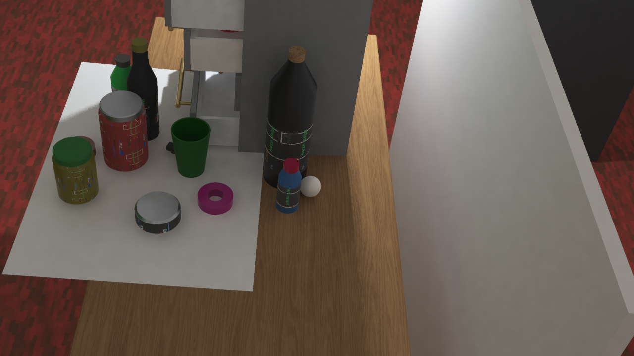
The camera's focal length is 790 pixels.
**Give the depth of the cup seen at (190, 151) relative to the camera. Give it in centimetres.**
153

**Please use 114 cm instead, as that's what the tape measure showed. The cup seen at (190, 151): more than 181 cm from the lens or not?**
No

